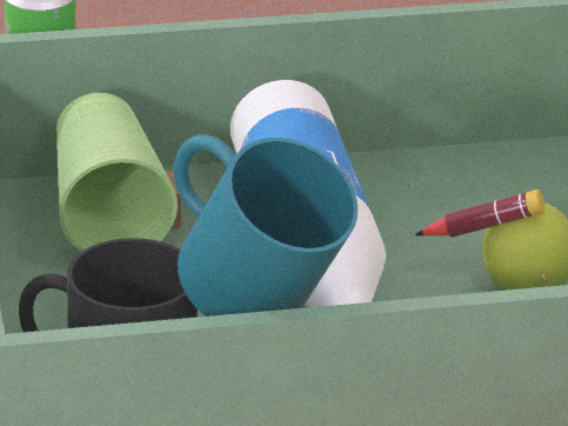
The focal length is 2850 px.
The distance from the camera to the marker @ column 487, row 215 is 2 meters.
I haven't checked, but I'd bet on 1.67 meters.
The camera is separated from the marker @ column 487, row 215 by 2 meters.
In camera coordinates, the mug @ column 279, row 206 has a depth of 1.88 meters.
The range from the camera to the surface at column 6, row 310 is 2 meters.
